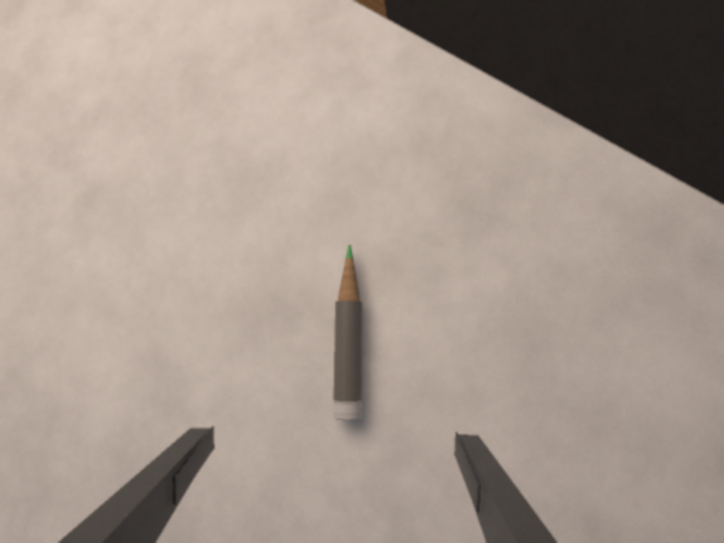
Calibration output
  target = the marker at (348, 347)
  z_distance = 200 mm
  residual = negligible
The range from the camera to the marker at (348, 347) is 200 mm.
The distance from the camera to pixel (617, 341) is 194 mm.
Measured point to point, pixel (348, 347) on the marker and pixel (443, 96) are 140 mm apart.
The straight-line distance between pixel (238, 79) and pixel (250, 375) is 169 mm.
